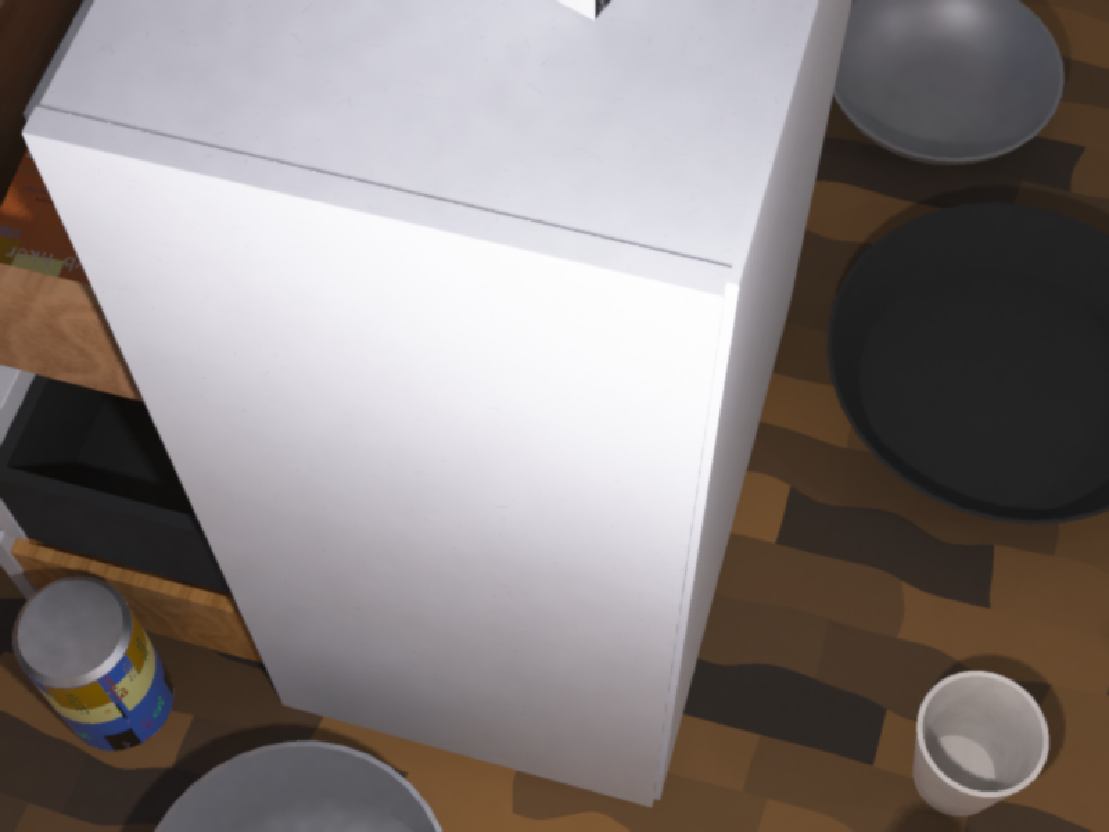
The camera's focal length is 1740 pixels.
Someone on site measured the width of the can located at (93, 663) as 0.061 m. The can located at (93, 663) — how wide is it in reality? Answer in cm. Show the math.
Real size = 6.1 cm (given)
There's nothing to calculate: the width is 6.1 cm.
